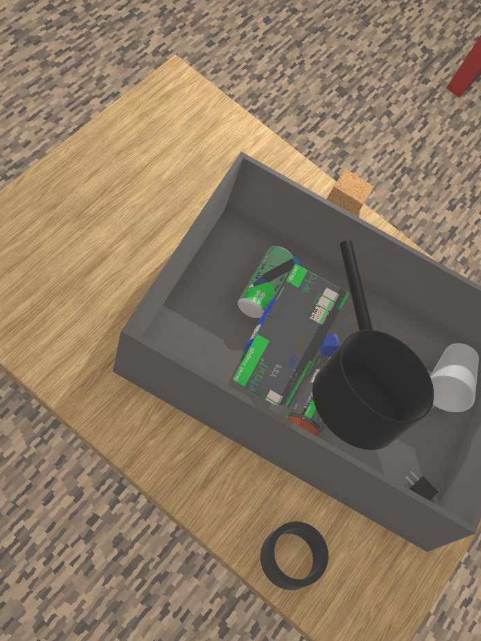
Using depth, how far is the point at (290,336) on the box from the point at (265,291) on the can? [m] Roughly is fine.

0.2

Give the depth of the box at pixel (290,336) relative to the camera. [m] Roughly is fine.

1.2

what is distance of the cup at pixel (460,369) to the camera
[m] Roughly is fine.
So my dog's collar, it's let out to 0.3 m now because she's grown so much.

1.4

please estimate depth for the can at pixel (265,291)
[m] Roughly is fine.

1.4

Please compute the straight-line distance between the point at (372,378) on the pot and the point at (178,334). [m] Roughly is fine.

0.3

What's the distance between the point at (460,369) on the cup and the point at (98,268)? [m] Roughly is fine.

0.7

